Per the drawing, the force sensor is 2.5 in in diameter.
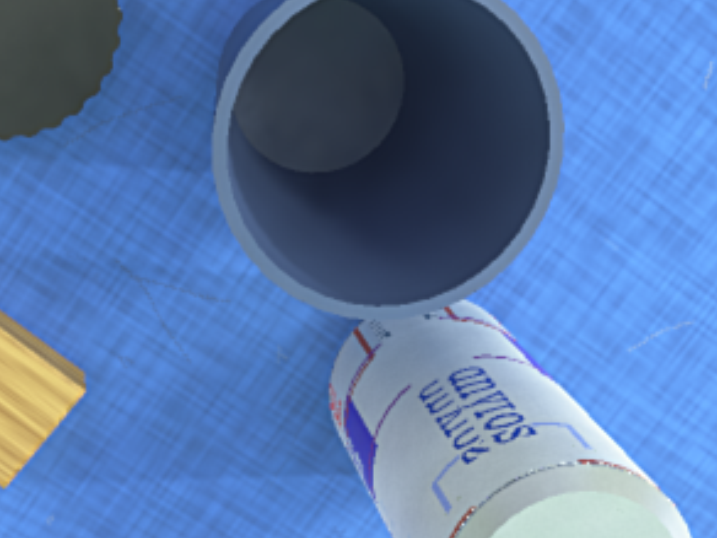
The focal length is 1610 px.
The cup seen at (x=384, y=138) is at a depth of 16.5 in.
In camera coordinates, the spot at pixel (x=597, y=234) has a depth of 17.4 in.
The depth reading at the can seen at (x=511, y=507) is 12.2 in.
